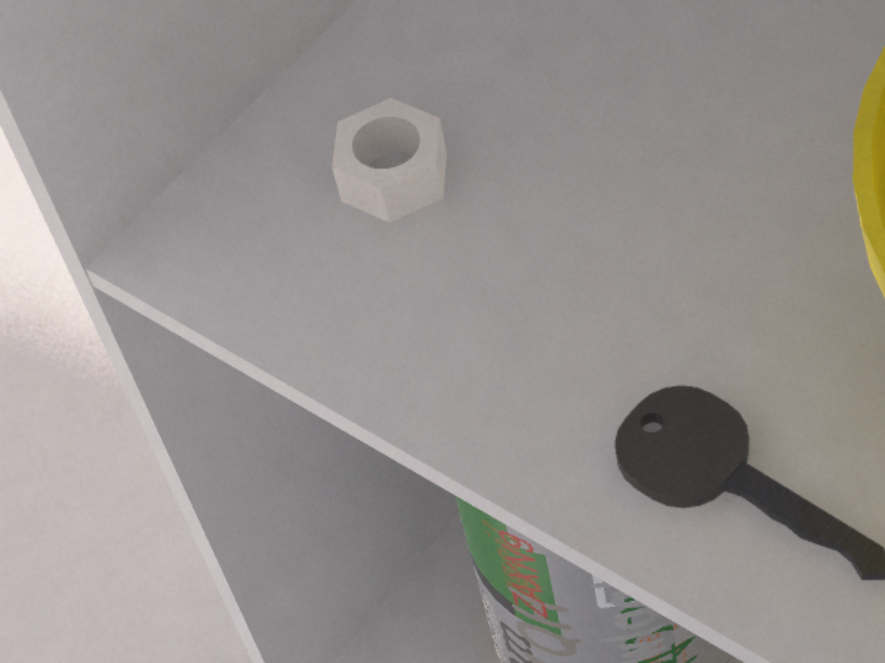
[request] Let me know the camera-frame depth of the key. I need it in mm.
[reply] approximately 354 mm
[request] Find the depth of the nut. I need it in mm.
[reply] approximately 400 mm
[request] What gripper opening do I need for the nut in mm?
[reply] approximately 21 mm
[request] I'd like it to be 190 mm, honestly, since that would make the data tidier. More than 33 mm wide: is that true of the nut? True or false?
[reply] false
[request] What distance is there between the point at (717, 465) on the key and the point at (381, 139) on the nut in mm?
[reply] approximately 97 mm
